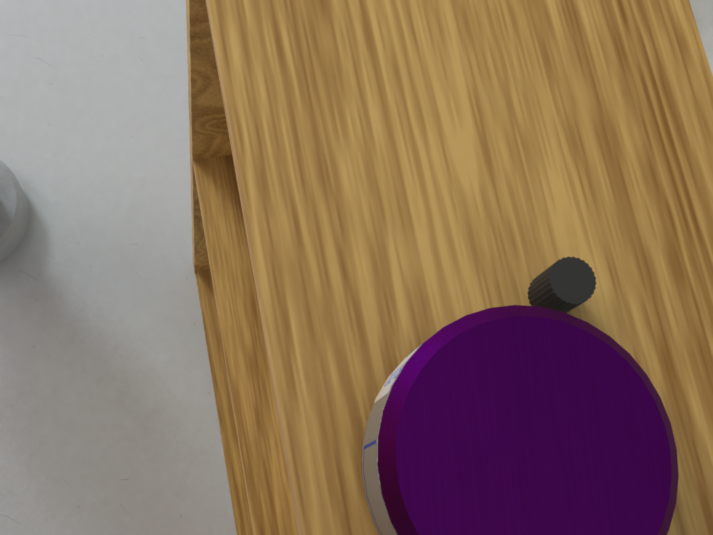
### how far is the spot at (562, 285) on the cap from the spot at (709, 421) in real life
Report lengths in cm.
~6.9 cm

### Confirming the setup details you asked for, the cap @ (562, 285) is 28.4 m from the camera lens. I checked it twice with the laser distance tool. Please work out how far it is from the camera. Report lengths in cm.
It looks closer to 28.4 cm, so I'd double-check that 28.4 m.

